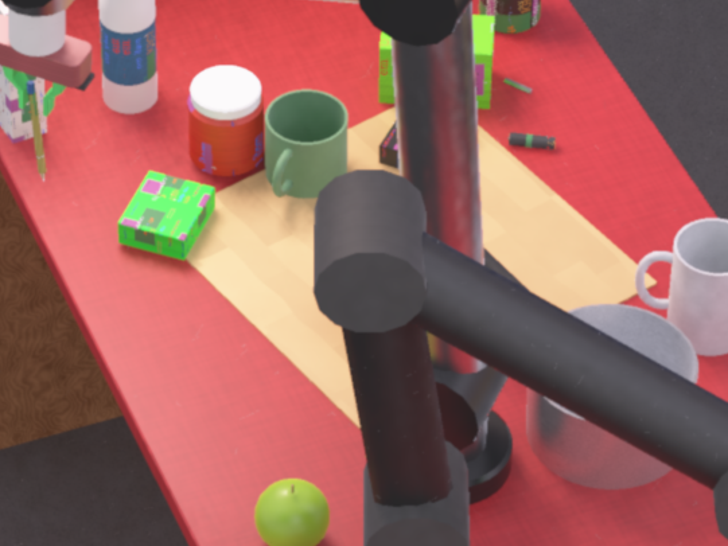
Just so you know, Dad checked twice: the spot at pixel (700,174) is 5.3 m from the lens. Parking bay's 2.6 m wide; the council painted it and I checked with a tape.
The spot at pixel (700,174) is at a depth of 5.3 m.
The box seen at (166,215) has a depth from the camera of 4.1 m.
